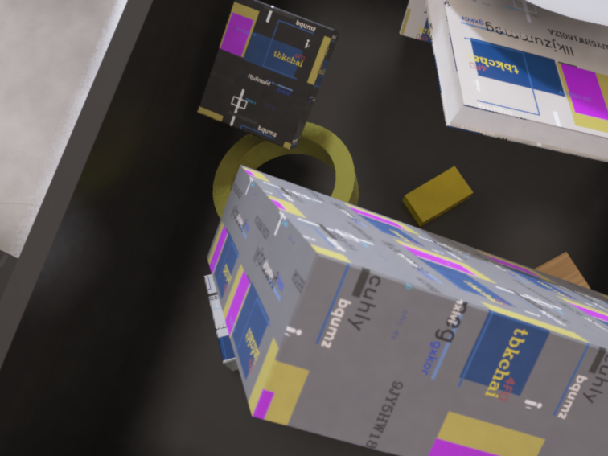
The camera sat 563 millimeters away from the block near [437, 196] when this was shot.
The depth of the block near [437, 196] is 563 millimeters.
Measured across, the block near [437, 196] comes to 28 millimeters.
